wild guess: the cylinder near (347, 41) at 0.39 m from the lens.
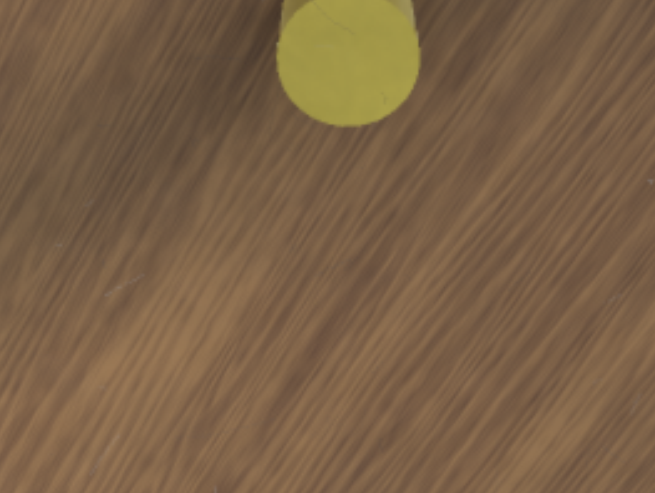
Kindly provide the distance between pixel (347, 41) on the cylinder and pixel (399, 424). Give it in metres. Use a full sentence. Between pixel (347, 41) on the cylinder and pixel (399, 424), the distance is 0.176 m.
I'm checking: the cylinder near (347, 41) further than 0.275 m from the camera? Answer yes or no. yes
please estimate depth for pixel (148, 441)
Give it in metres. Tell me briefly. Pixel (148, 441) has a depth from the camera of 0.526 m.
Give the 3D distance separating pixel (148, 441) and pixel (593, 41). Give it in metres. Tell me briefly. The 3D distance between pixel (148, 441) and pixel (593, 41) comes to 0.23 m.
